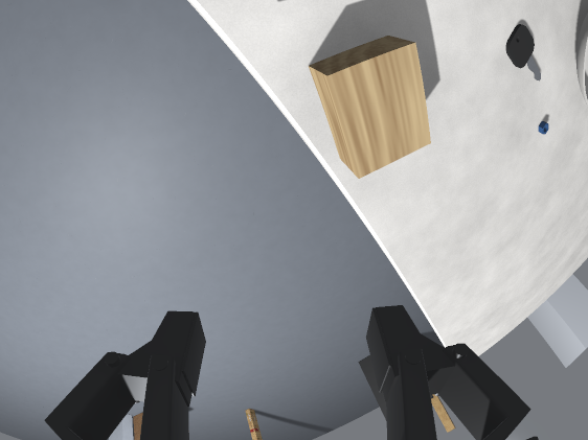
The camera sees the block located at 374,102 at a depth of 13 centimetres.
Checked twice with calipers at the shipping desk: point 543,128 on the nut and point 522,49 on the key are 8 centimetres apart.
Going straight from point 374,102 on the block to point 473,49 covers 9 centimetres.
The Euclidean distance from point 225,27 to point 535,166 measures 28 centimetres.
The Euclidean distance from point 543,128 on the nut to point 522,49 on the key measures 8 centimetres.
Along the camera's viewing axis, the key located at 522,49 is 16 centimetres out.
